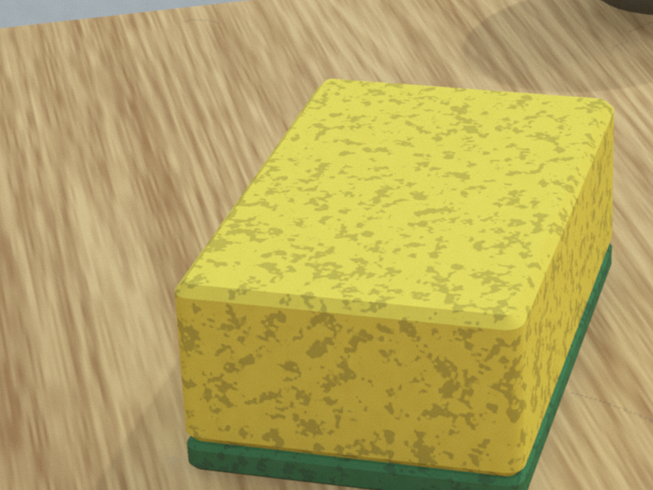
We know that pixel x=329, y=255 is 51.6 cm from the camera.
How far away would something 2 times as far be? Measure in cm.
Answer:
103.2 cm
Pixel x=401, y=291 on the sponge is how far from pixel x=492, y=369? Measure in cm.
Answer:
2.6 cm
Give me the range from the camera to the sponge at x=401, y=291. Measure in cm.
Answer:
49.9 cm
